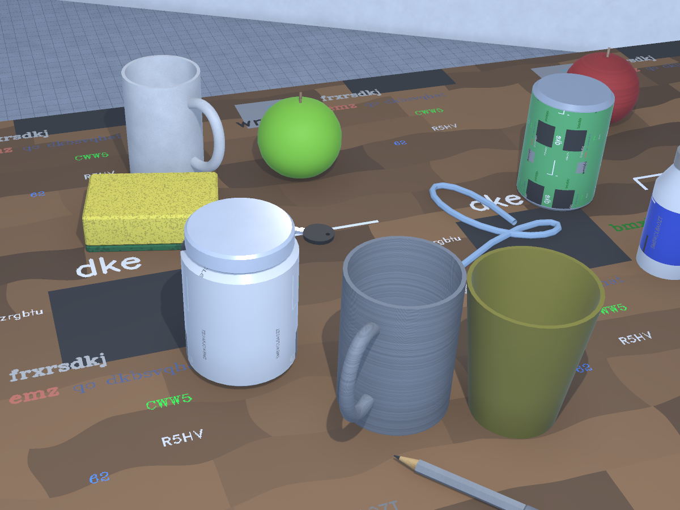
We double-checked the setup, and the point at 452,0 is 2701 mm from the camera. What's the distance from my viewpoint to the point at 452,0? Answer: 2701 mm
